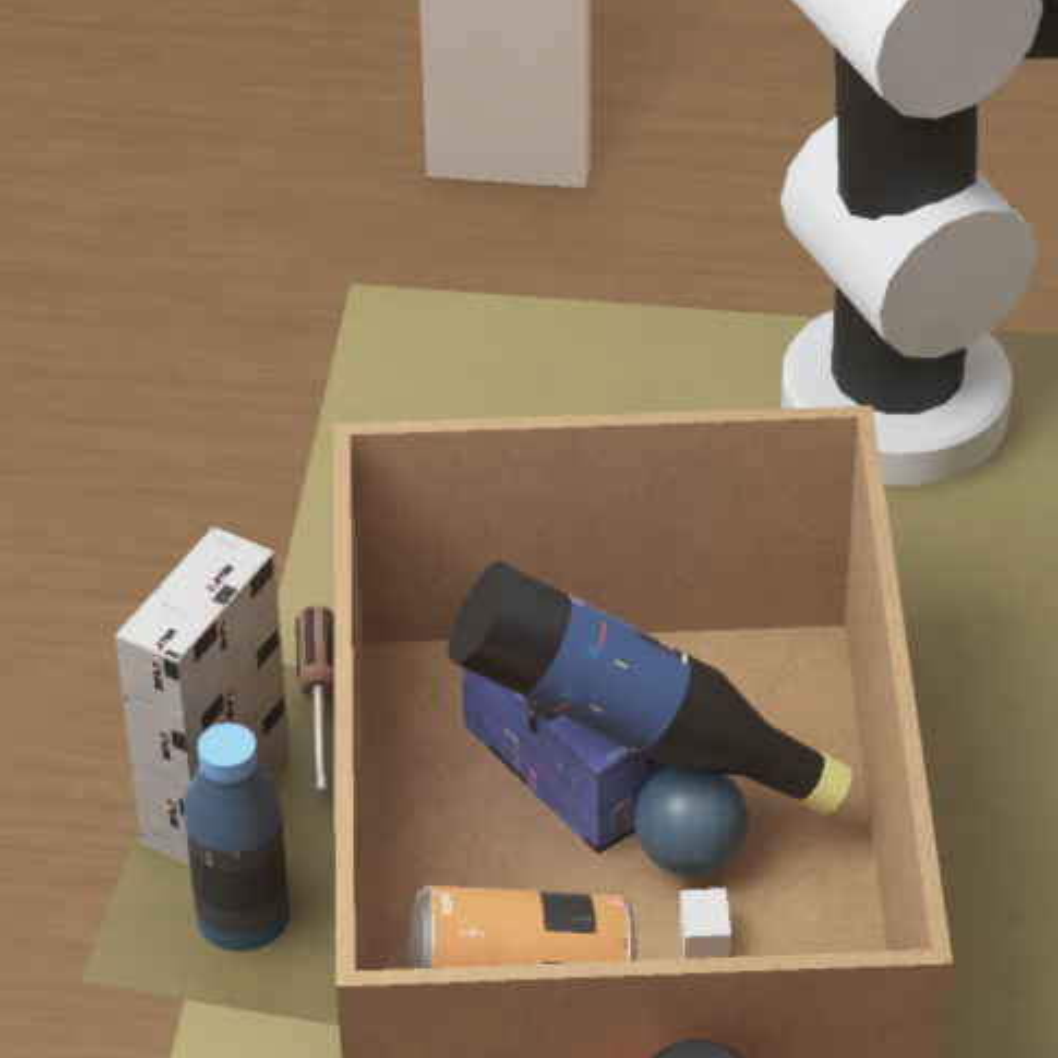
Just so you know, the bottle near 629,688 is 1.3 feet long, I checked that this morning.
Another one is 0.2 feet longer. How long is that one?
1.5 feet.
